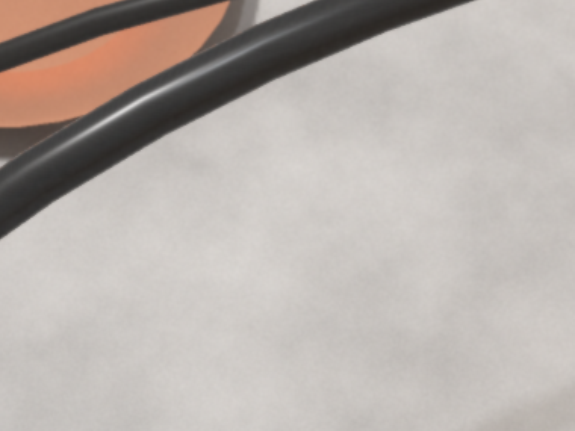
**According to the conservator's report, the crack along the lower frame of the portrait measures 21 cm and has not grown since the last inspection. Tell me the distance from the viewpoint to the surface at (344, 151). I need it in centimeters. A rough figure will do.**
48 cm.

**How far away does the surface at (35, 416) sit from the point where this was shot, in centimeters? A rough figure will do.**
43 cm.

